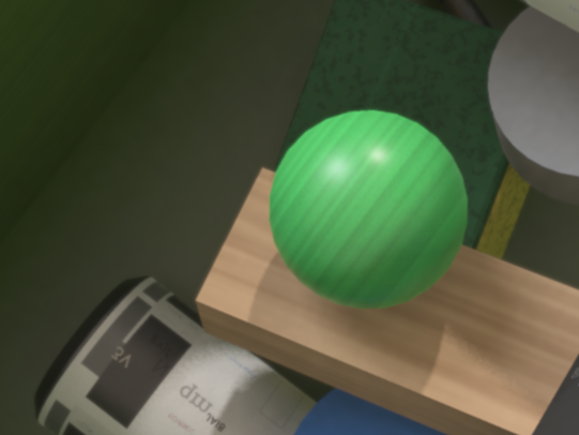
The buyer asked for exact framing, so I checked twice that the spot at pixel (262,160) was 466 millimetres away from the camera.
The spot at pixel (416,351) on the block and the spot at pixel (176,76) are 188 millimetres apart.
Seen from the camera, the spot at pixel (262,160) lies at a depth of 466 millimetres.
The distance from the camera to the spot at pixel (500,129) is 348 millimetres.
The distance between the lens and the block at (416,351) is 323 millimetres.
